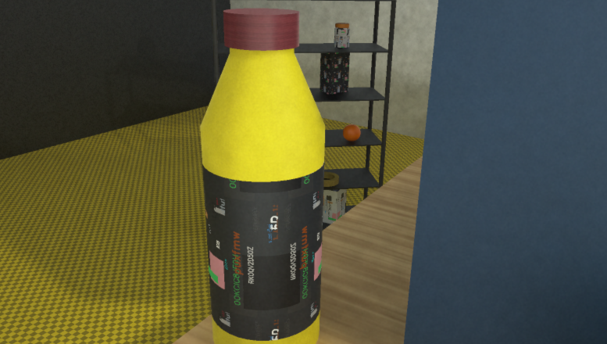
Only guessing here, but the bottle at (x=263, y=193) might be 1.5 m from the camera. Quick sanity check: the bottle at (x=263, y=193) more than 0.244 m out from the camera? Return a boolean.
False

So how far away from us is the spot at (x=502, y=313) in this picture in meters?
0.209

